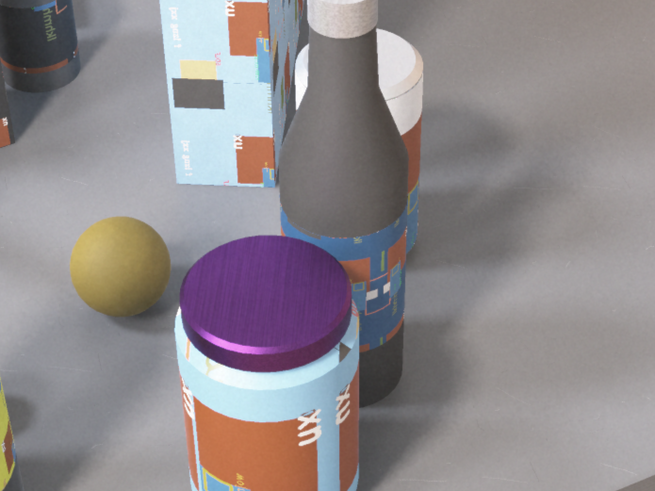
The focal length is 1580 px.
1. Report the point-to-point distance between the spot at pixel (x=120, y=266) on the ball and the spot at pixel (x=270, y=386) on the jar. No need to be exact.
Roughly 7in.
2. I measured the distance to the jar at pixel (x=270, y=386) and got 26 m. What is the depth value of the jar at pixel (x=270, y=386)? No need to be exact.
That 26 m doesn't fit this picture. I'd estimate 26in.
